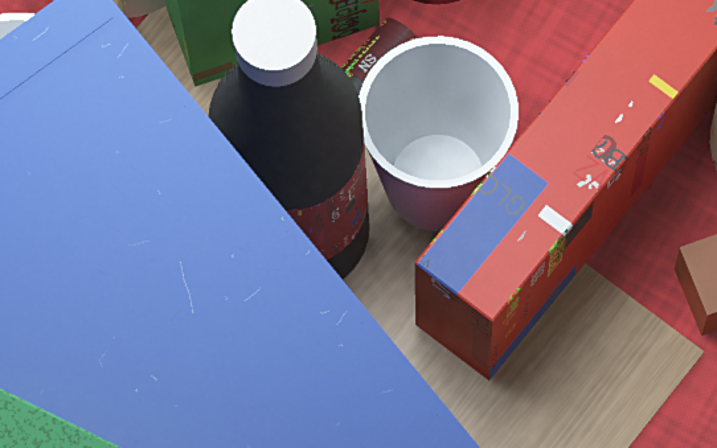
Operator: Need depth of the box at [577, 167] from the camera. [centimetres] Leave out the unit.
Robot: 129.6
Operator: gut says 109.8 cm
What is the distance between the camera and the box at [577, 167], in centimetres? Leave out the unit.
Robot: 129.6
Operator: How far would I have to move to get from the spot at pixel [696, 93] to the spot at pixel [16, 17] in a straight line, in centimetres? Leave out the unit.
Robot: 28.3
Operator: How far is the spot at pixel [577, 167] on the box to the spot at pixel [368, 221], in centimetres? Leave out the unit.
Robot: 11.4
